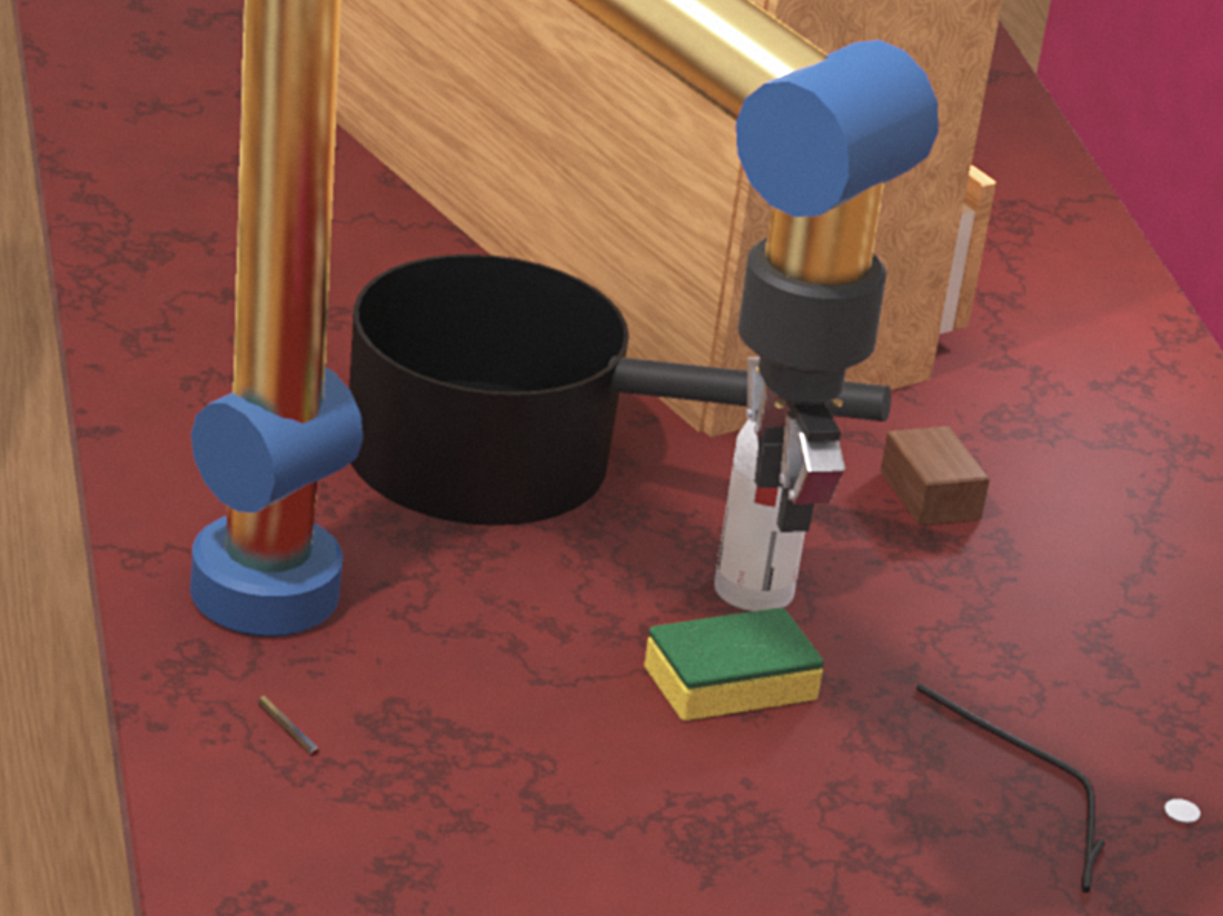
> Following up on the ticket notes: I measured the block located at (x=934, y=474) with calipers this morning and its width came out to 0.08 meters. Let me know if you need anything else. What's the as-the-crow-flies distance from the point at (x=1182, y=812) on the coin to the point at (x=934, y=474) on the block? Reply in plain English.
Straight line: 0.4 meters.
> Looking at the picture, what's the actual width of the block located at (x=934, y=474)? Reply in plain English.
0.08 meters wide.
